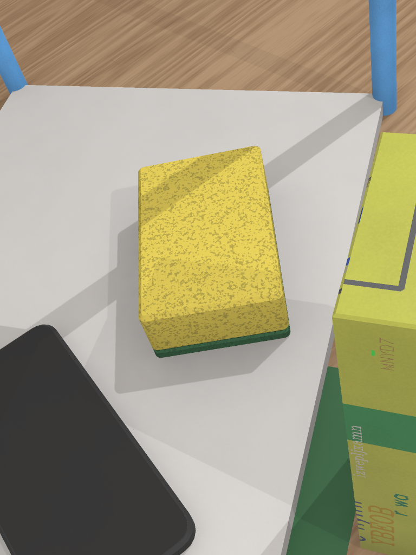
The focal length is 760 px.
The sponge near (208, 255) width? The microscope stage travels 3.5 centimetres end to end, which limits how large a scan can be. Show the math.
Depth ≈ 36.4 cm
Opposite edges: (138, 262), (276, 241)
Size in pixels = sqrt((276 - 138)^2 + (262 - 241)^2) = 140 px
Physical size = depth * size in pixels / focal length = 36.4 * 140 / 760 = 6.7 cm
